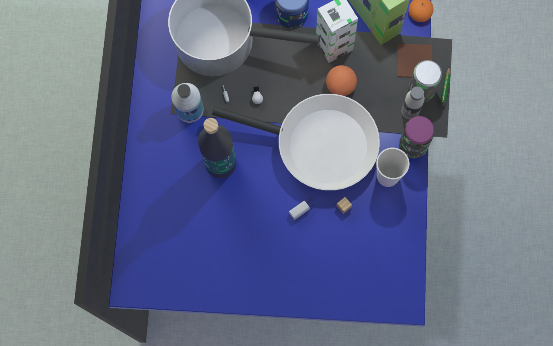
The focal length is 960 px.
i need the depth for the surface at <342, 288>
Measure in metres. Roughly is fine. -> 2.2
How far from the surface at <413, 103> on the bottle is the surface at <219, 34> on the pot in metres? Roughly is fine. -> 0.5
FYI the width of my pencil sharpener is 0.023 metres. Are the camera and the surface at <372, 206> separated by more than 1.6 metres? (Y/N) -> Y
